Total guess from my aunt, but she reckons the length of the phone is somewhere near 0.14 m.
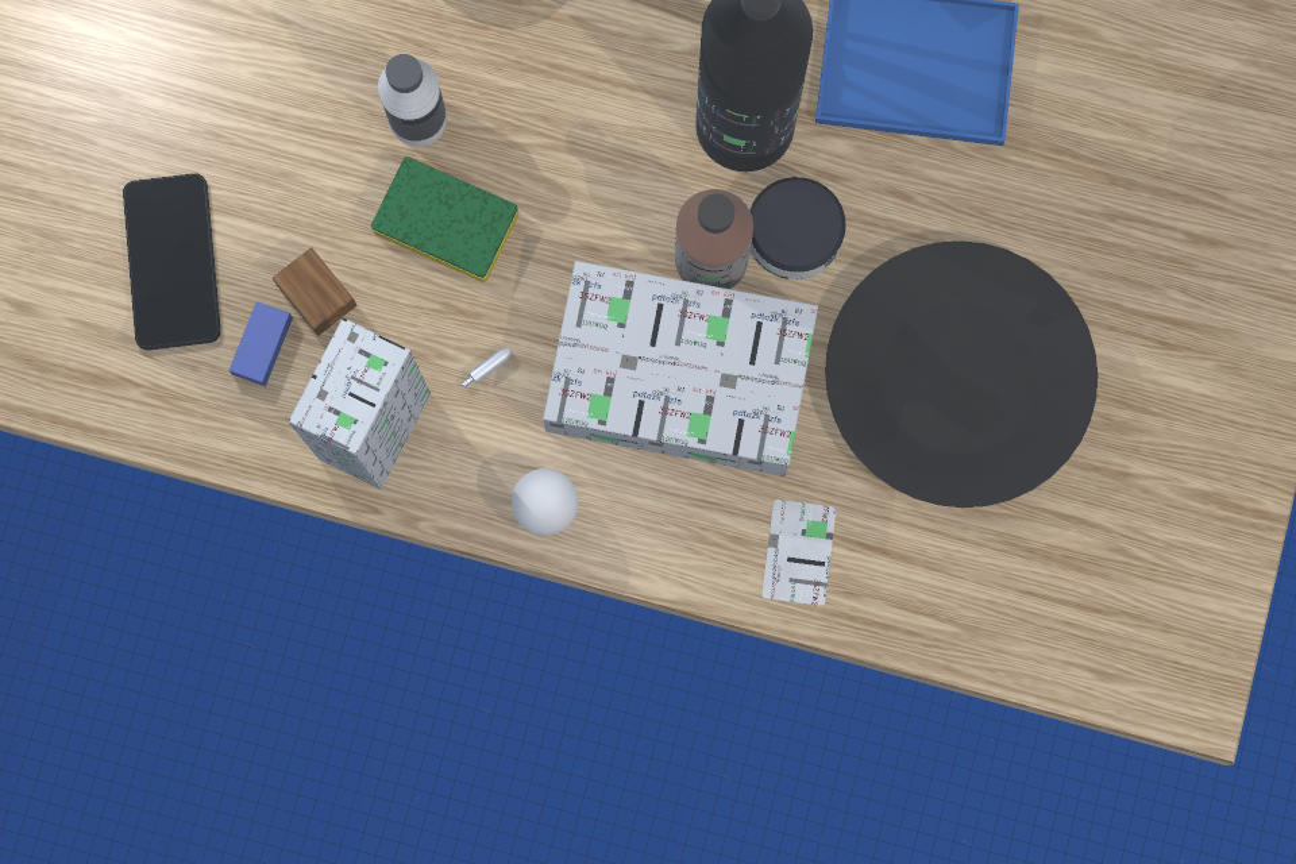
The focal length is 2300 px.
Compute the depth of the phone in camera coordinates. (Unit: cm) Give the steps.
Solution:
Real span ≈ 15.2 cm
Opposite edges: (163, 177), (179, 345)
Span in pixels = √((179 − 163)² + (345 − 177)²) = 169 px
Depth = focal length × real span / span in pixels = 2300 × 15.2 / 169 = 206.9 cm
